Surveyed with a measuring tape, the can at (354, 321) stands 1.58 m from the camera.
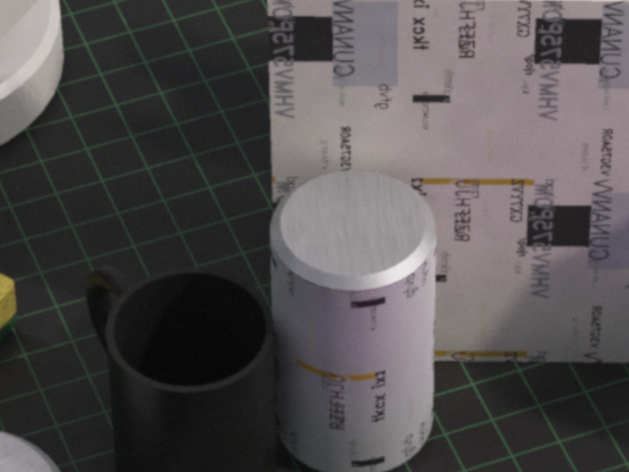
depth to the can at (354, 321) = 1.58 m
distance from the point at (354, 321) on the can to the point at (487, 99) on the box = 0.1 m
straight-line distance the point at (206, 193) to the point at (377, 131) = 0.19 m
